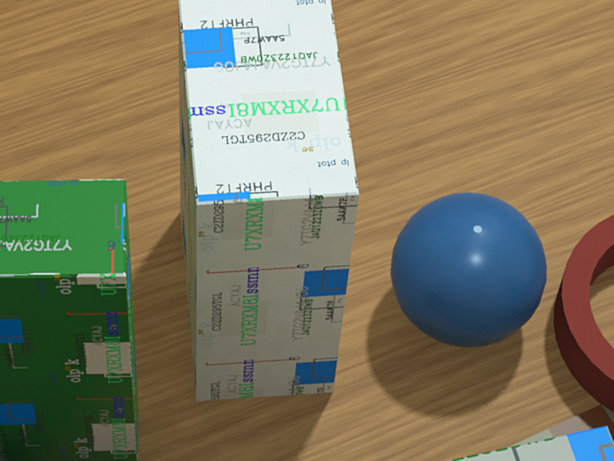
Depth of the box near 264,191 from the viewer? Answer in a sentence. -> The scene depth at the box near 264,191 is 705 mm.
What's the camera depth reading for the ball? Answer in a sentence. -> The ball has a depth from the camera of 799 mm.
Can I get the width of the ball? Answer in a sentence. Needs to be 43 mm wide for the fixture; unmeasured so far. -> The physical width of the ball comes out to 65 mm.
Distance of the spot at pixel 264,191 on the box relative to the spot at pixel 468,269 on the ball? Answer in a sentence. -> The straight-line distance between the spot at pixel 468,269 on the ball and the spot at pixel 264,191 on the box is 134 mm.
